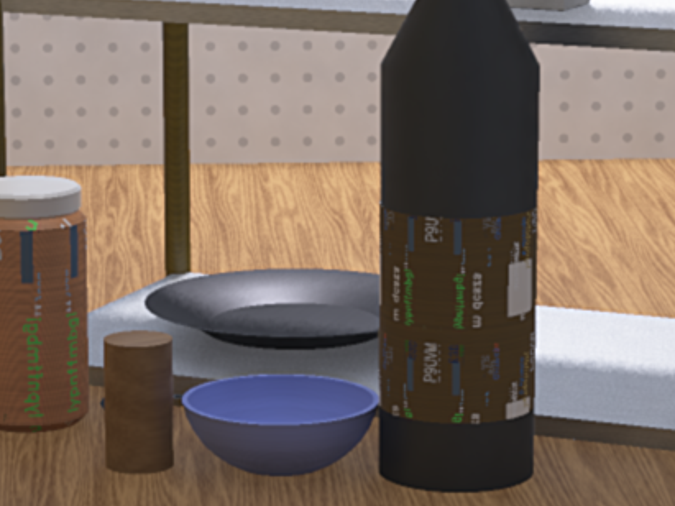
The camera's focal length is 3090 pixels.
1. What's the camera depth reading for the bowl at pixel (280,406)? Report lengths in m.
The depth is 1.81 meters.
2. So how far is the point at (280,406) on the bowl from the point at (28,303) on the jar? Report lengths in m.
Looks like 0.16 meters.
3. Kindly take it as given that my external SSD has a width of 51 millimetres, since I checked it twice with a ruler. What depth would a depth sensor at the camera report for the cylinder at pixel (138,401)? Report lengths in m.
The cylinder at pixel (138,401) sits about 1.74 meters away.
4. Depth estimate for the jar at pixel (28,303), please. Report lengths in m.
1.81 meters from the camera.
